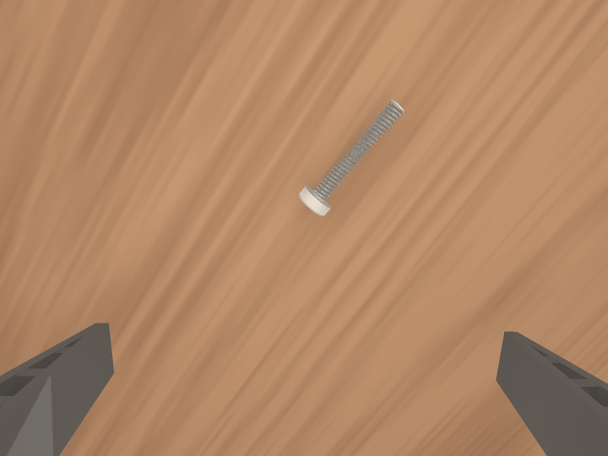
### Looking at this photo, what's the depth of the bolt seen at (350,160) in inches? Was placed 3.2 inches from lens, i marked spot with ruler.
The camera is 3.2 inches from the bolt seen at (350,160).

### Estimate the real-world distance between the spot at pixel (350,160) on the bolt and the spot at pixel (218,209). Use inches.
I get 1.2 inches.

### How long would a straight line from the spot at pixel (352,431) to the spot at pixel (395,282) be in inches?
I get 1.8 inches.

